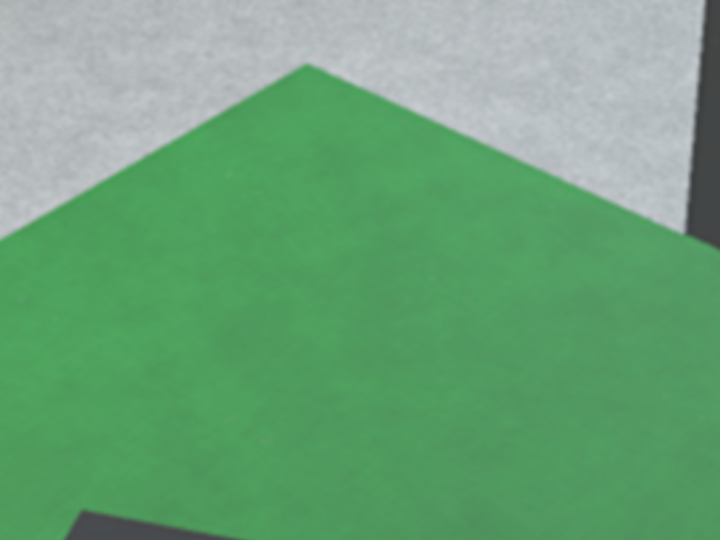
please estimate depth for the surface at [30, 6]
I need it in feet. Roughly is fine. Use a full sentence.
Relative to the camera, the surface at [30, 6] sits at a depth of 11 ft.
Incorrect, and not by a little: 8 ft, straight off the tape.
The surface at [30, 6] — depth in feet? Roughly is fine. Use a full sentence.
Seen from the camera, the surface at [30, 6] lies at a depth of 8 ft.
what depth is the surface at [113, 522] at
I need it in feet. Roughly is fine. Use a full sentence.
The camera depth at the surface at [113, 522] is 3 ft.
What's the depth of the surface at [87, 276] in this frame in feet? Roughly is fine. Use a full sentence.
The surface at [87, 276] has a depth from the camera of 4 ft.
